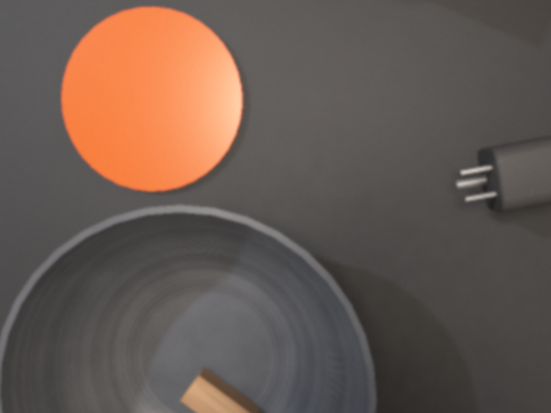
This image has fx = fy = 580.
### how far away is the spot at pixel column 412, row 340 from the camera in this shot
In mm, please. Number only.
301

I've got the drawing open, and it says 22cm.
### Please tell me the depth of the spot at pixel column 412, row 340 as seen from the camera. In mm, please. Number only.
220

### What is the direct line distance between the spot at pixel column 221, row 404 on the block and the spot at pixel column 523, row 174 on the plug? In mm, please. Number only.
135

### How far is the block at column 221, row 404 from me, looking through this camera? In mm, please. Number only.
214

